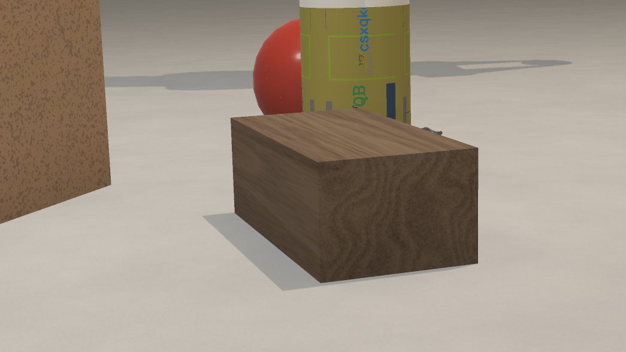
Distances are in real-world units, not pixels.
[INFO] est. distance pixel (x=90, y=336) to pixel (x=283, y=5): 81.1 inches.
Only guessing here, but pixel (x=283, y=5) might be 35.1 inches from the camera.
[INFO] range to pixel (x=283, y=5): 92.5 inches.
